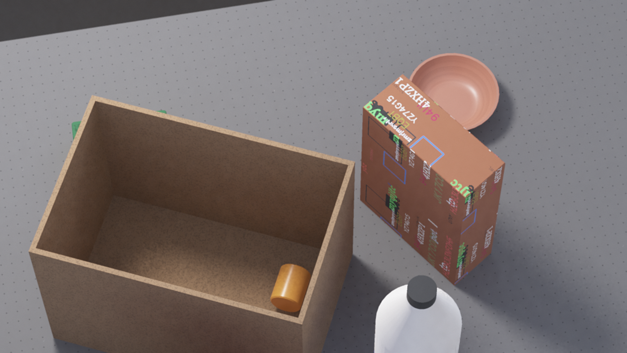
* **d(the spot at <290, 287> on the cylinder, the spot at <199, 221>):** 15 centimeters
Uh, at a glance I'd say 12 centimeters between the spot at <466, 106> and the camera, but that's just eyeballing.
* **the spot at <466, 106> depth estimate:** 244 centimeters
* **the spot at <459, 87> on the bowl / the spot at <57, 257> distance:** 60 centimeters
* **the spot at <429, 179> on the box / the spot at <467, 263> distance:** 17 centimeters
